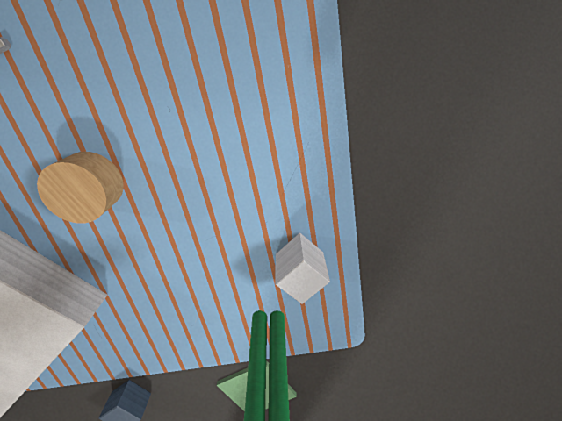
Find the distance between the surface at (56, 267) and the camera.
~0.224 meters
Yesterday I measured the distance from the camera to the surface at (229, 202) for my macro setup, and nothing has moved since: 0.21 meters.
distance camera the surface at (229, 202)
0.21 meters
